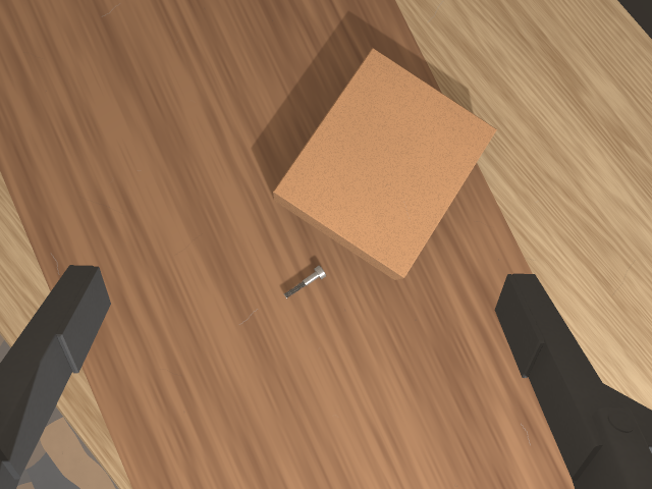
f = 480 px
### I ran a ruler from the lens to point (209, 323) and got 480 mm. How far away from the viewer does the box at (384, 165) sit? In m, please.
0.466

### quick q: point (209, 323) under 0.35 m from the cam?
no

